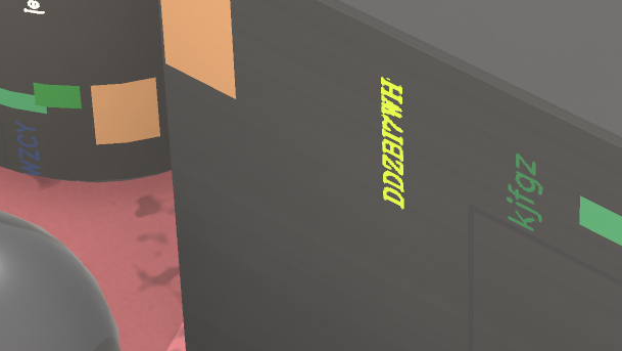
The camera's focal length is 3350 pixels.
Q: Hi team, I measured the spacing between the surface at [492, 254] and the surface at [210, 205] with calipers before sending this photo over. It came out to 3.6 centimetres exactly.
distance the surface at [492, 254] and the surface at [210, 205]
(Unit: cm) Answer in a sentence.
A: The Euclidean distance from the surface at [492, 254] to the surface at [210, 205] measures 3.6 centimetres.
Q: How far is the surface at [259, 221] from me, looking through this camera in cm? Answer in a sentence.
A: The camera sees the surface at [259, 221] at a depth of 32.2 centimetres.
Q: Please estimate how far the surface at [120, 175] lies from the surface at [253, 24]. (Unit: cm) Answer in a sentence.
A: A straight line from the surface at [120, 175] to the surface at [253, 24] would be 6 centimetres long.
